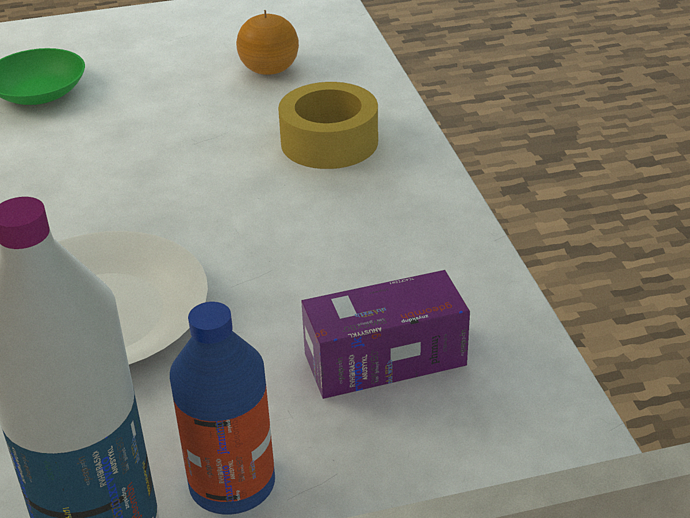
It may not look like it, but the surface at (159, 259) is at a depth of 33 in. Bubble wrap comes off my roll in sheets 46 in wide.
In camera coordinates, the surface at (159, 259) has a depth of 33 in.
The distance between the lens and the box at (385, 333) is 28 in.
